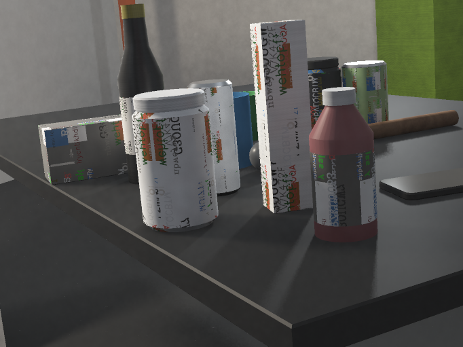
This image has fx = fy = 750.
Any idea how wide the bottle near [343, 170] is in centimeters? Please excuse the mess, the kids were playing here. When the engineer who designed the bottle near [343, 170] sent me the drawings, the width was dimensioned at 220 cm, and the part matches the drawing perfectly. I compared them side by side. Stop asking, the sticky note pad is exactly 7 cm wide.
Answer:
Roughly 5.7 cm. The 220 cm figure must have the wrong number or unit.
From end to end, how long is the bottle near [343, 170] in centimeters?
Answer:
13.9 cm
